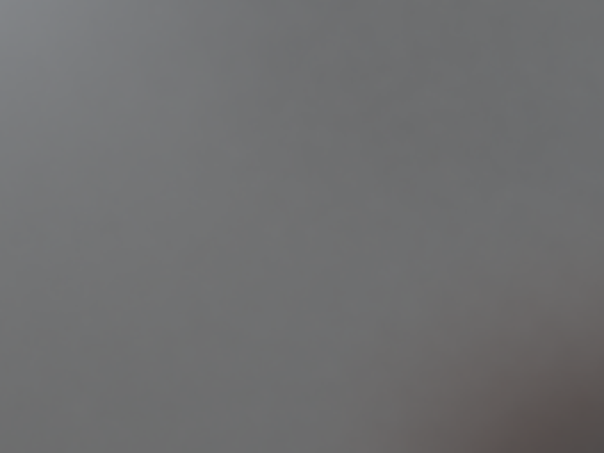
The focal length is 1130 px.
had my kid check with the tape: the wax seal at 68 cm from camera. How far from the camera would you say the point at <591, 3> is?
Somewhere near 20.9 cm.
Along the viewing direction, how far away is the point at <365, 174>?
It's 23.2 cm away.
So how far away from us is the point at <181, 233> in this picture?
Somewhere near 24.5 cm.
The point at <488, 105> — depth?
I'd say 22.1 cm.
